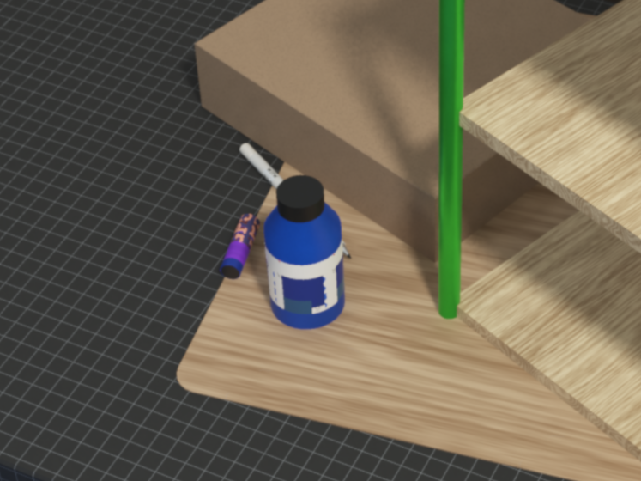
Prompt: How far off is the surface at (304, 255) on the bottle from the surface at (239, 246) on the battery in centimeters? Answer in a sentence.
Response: The distance is about 9.7 cm.

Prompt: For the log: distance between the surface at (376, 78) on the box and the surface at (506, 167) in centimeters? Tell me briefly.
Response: Roughly 11.6 cm.

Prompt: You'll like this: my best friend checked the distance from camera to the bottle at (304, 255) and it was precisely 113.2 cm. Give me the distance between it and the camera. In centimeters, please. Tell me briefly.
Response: From what you told me, 113.2 cm.

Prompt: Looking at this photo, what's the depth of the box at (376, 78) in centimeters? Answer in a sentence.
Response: The depth is 126.3 cm.

